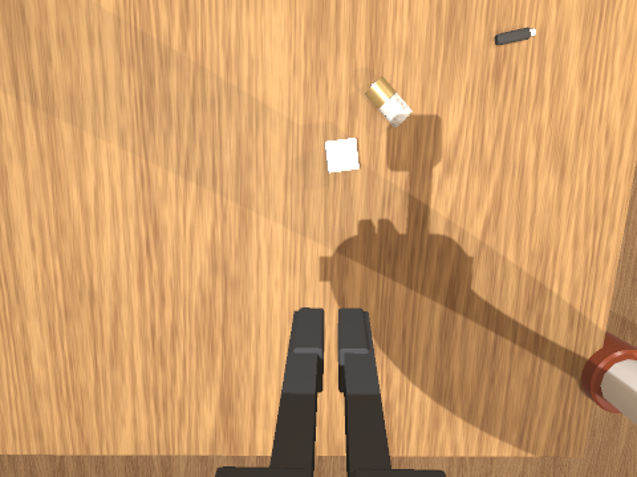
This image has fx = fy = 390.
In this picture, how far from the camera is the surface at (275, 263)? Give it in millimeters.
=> Estimated at 466 millimetres.
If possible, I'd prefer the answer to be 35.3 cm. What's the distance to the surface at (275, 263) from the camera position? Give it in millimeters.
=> 466 millimetres or so.
